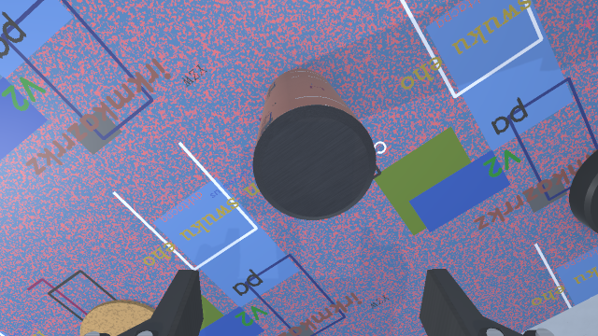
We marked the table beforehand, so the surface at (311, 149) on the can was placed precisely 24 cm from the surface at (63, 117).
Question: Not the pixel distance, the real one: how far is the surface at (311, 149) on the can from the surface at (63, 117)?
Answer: 24 cm.

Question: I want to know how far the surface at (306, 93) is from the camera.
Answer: 18.2 cm.

